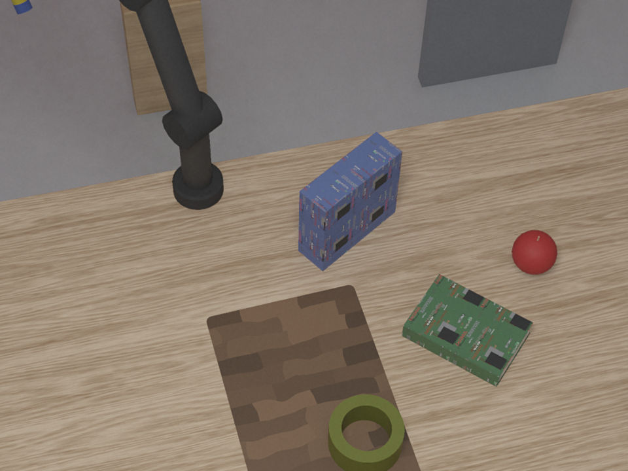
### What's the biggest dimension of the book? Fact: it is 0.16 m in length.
0.16 m

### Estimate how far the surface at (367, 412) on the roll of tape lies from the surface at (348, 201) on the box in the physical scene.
0.31 m

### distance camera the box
1.85 m

